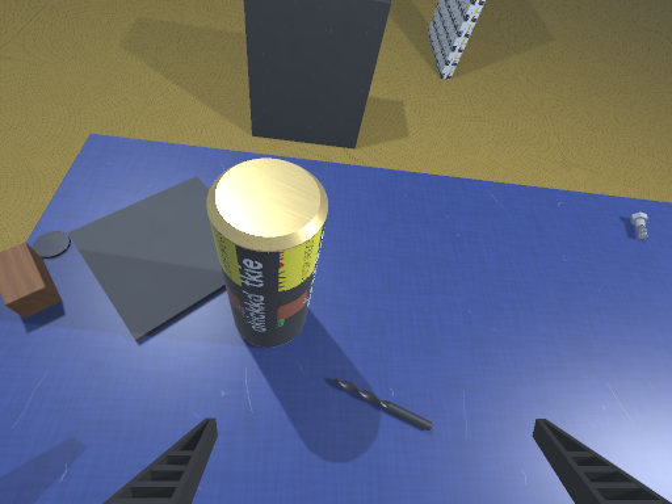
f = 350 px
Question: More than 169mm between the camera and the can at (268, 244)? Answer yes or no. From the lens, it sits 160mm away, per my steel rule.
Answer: No

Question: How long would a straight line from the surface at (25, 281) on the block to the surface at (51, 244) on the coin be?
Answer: It comes to 53mm.

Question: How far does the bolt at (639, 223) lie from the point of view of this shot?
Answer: Depth: 419mm.

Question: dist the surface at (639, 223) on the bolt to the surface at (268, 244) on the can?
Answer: 474mm

